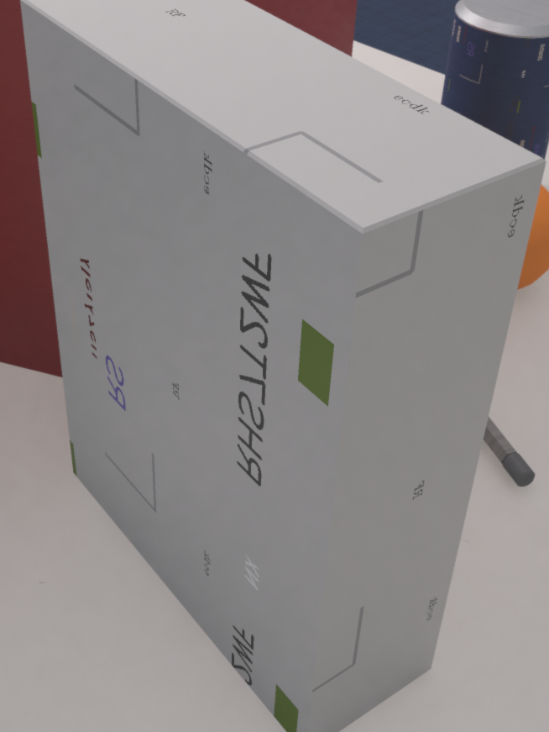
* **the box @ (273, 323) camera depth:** 10.6 in
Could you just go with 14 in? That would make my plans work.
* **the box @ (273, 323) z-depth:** 10.6 in
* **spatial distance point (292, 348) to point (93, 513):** 7.9 in
